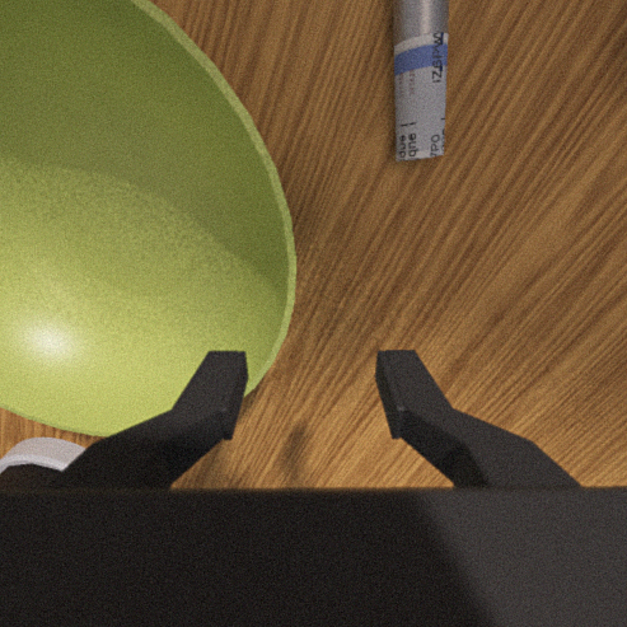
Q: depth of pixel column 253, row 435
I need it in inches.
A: 9.9 inches
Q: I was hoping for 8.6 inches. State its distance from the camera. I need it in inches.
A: 9.9 inches
